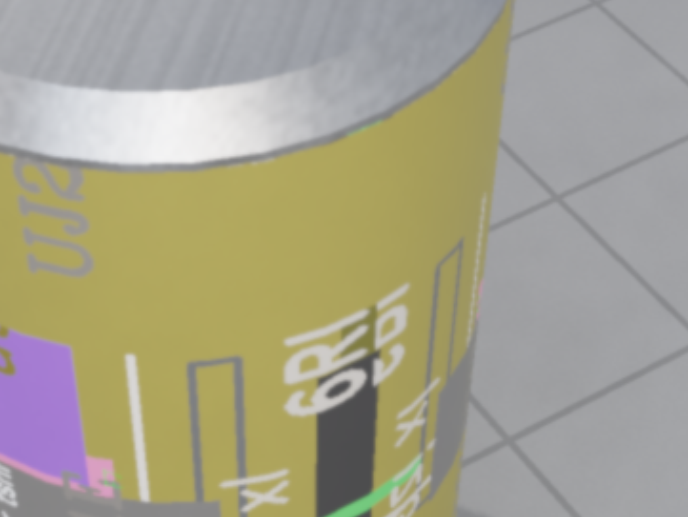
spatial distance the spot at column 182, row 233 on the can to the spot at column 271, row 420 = 2.8 centimetres.
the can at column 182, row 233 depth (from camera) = 15.5 centimetres.
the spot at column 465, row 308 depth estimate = 19 centimetres.
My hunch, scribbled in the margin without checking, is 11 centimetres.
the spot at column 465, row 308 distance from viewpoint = 19 centimetres.
